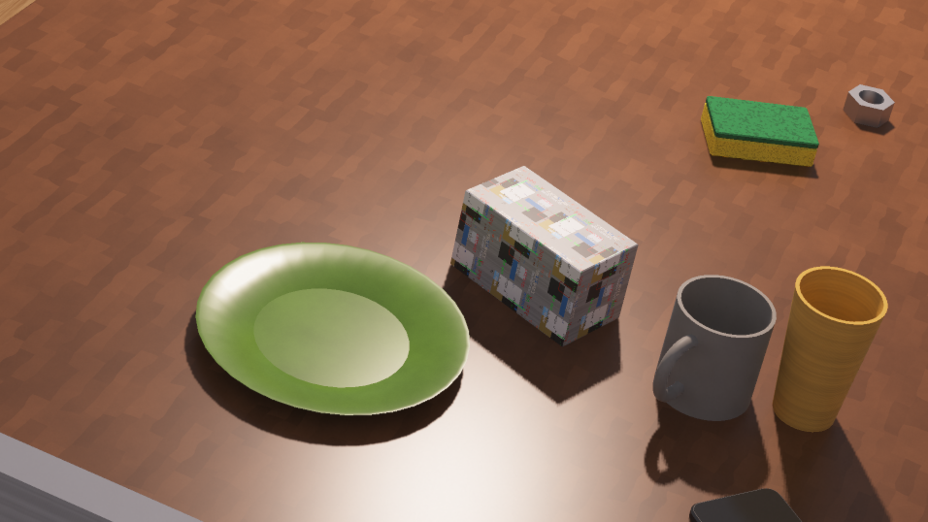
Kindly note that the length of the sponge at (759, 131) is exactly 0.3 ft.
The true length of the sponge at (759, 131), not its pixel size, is 0.3 ft.
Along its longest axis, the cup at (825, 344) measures 0.4 ft.
